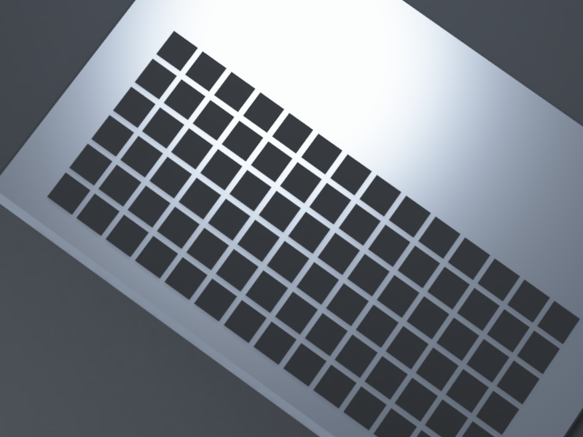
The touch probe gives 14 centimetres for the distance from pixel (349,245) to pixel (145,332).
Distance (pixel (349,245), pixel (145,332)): 14 centimetres.
